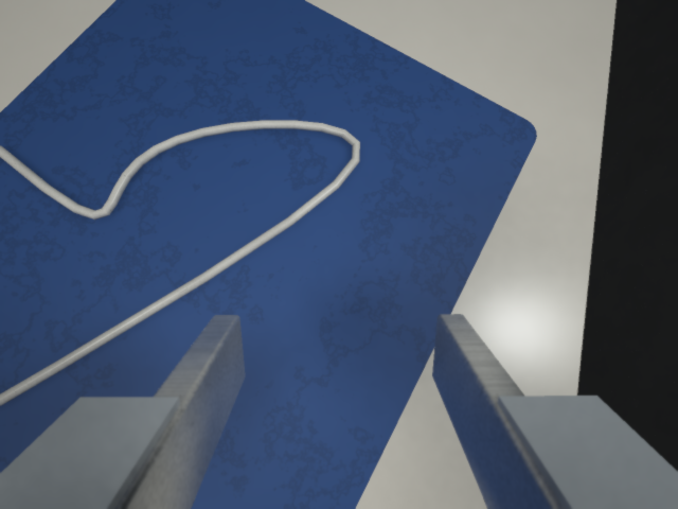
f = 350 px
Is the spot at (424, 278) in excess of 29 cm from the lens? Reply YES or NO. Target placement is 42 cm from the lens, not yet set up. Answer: NO
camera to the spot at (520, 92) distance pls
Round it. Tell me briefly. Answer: About 24 cm.
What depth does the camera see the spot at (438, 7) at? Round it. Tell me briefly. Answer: Looks like 25 cm.
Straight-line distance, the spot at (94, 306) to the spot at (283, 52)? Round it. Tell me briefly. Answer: About 19 cm apart.
